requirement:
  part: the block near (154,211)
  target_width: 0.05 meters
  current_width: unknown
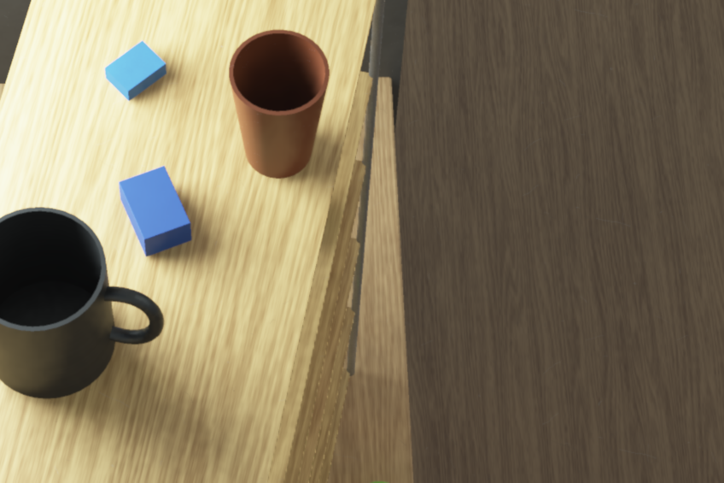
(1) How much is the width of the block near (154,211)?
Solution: It's about 0.04 meters across.
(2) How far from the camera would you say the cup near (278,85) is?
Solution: Approximately 1.6 meters.
